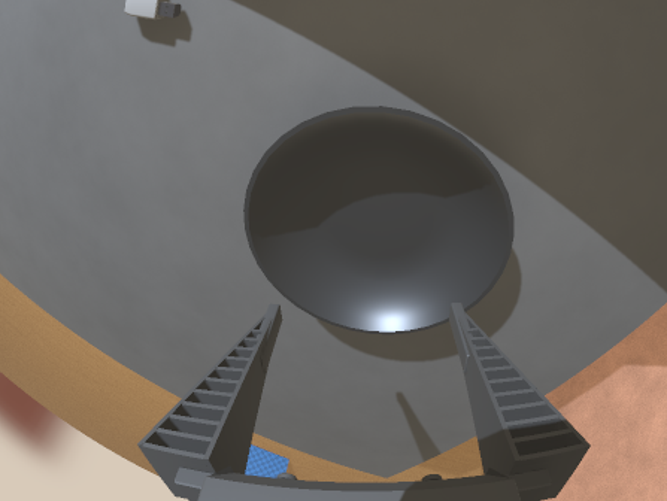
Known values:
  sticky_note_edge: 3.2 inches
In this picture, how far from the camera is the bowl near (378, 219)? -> About 9.4 inches.
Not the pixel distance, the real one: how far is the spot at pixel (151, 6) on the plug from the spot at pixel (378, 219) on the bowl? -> Close to 7.6 inches.
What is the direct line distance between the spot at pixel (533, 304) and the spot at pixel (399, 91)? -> Looks like 7.4 inches.
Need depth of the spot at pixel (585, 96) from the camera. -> Its depth is about 6.6 inches.
